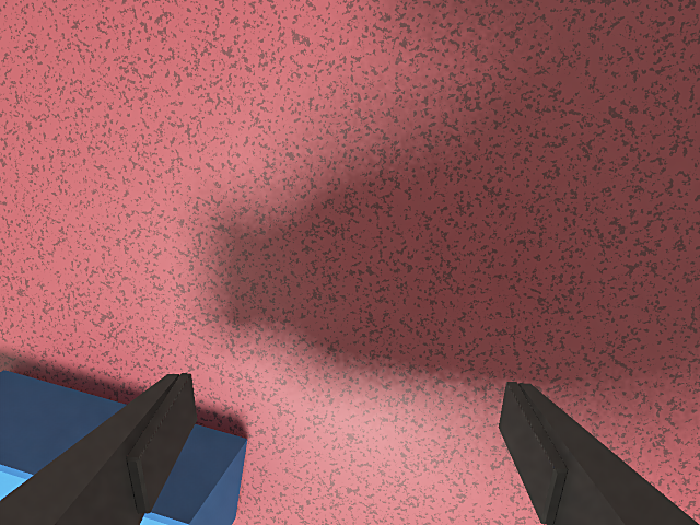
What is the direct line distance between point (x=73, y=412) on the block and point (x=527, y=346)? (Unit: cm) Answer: 13.9 cm.
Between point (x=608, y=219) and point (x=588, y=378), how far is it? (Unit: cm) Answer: 4.4 cm.
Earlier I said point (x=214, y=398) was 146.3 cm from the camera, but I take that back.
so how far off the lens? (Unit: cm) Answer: 13.7 cm.
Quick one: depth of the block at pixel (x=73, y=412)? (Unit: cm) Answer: 13.4 cm.
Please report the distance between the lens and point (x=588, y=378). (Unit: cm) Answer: 11.6 cm.
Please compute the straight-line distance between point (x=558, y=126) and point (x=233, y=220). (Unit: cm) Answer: 9.1 cm.
